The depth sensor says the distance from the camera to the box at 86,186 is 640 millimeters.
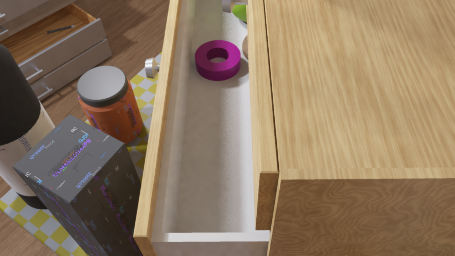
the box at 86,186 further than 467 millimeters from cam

Yes.

